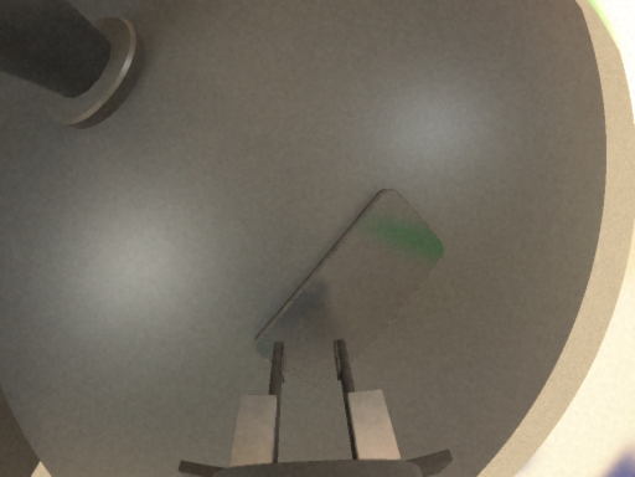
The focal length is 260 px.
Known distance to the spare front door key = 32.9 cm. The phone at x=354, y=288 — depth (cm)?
17.3

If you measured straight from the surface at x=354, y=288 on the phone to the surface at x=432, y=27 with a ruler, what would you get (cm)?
23

